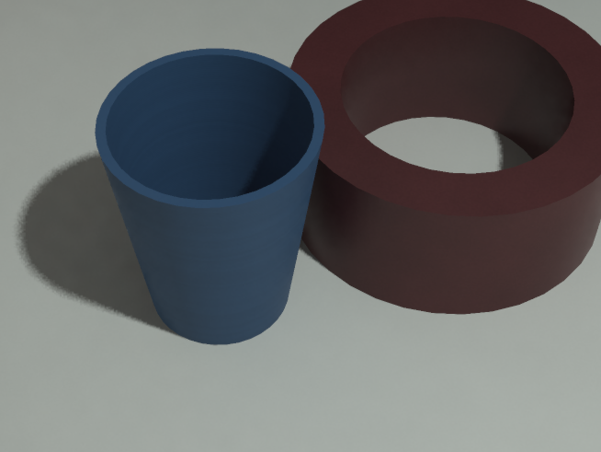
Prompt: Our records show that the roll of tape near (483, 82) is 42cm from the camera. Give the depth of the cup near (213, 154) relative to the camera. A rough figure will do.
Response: 37cm

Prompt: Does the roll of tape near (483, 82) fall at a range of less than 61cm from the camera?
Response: Yes

